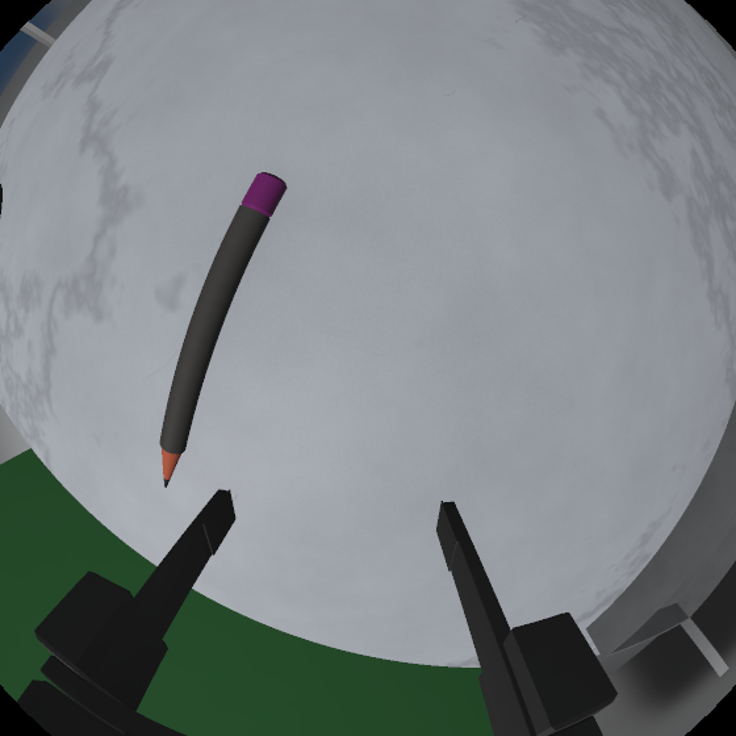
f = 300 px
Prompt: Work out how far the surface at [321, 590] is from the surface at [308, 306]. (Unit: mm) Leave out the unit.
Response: 123

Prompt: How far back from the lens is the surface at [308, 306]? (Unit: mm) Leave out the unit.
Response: 88

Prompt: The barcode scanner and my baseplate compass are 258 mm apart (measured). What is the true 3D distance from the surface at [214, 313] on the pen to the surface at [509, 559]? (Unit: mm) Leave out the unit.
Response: 152

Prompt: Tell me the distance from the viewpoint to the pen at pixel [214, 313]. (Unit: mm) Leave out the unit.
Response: 79

